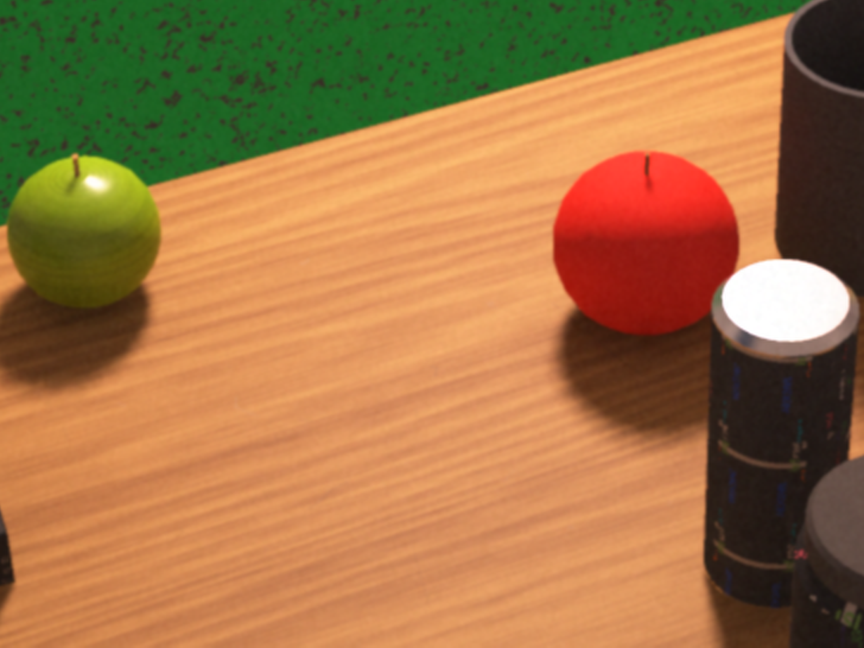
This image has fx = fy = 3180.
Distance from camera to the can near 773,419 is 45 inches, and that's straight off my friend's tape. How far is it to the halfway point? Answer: 22.5 inches.
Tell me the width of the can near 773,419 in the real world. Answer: 2 inches.
